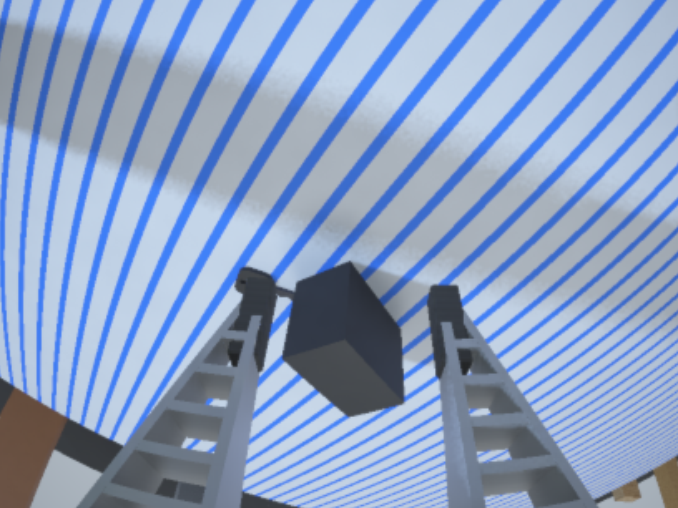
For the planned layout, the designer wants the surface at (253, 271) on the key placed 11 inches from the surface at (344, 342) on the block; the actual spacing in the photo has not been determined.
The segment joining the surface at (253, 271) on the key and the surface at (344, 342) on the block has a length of 3 inches.
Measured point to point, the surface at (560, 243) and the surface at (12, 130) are 14 inches apart.
